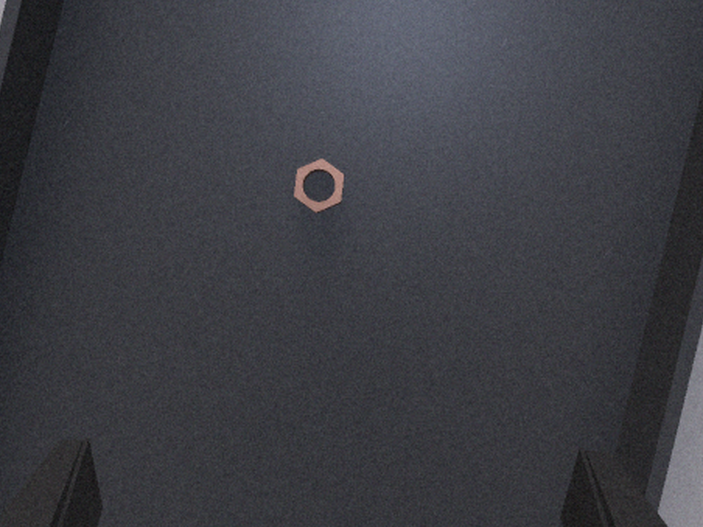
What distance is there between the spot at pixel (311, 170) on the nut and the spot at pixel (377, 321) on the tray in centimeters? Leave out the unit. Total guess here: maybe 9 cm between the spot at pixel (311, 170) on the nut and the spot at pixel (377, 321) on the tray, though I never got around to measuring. 4.6
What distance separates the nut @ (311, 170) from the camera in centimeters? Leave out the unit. 23.3
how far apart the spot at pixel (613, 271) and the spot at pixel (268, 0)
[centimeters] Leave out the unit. 12.2
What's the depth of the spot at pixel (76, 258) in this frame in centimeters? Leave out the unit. 23.9
